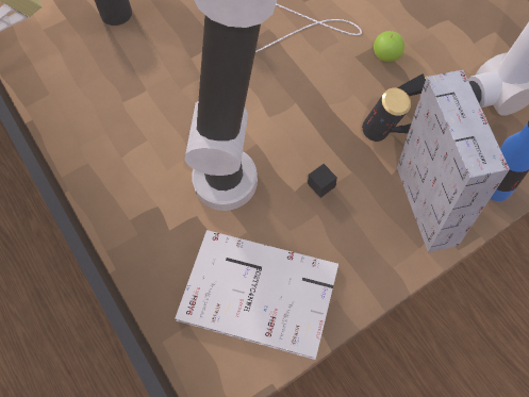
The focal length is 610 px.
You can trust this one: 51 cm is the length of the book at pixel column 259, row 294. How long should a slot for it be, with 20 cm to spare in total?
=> 71 cm
